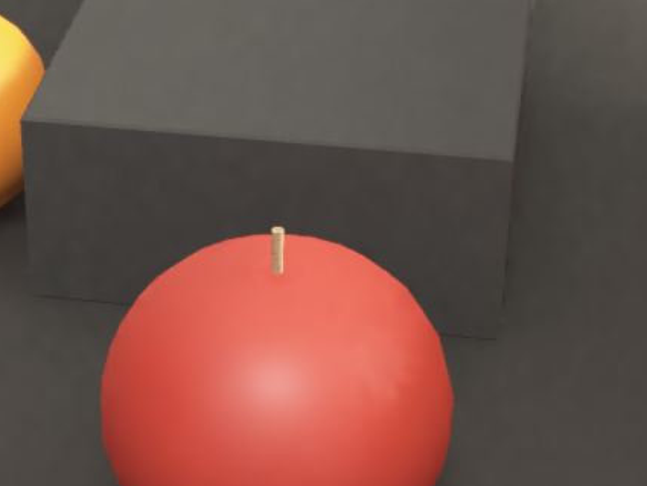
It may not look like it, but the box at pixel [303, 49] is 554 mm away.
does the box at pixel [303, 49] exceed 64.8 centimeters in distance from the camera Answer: no
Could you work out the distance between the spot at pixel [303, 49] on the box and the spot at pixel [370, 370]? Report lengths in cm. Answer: about 15.3 centimeters
